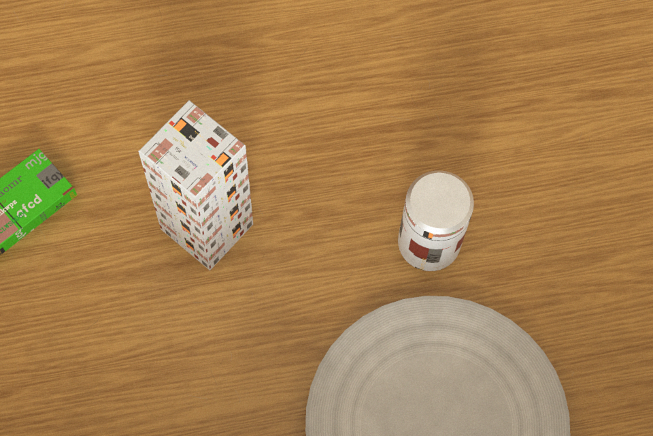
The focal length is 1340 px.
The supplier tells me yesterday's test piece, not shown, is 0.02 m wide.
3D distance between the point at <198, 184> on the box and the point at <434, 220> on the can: 0.24 m
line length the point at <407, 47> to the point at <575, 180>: 0.24 m
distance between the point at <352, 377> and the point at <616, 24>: 0.51 m
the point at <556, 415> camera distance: 1.33 m
